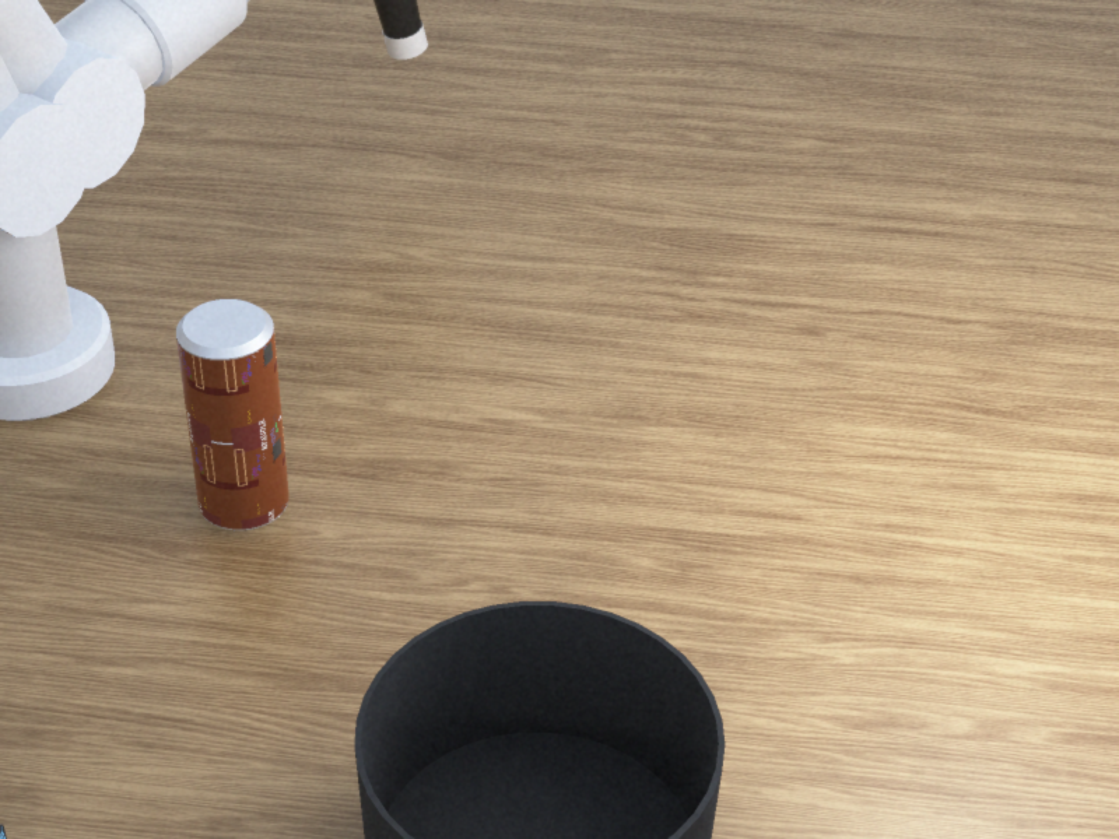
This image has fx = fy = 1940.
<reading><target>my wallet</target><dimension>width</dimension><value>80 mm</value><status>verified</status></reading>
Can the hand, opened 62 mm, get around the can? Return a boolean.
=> True
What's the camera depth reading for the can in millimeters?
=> In camera coordinates, the can has a depth of 1064 mm.
